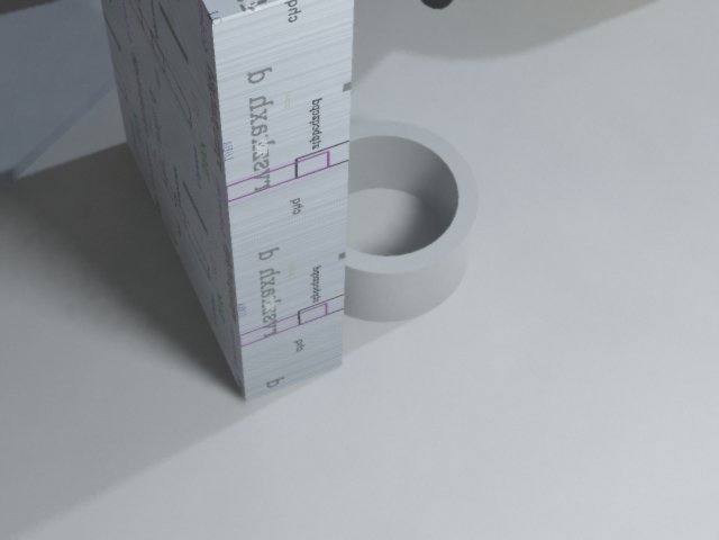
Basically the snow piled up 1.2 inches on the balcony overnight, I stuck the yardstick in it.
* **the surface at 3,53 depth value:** 32.6 inches
